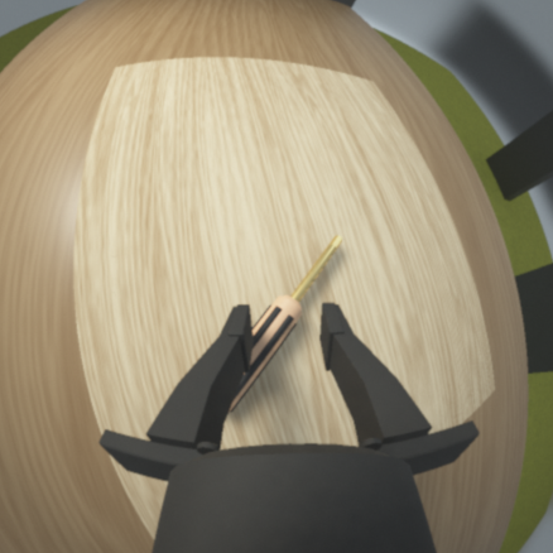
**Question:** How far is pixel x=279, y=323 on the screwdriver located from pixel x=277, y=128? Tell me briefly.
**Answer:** Roughly 0.169 m in a straight line.

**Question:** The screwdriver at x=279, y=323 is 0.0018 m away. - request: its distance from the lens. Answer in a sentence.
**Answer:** I think there's been a mix-up: it looks like 0.135 m, not 0.0018 m.

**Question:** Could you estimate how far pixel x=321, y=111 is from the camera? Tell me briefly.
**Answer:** Around 0.222 m.

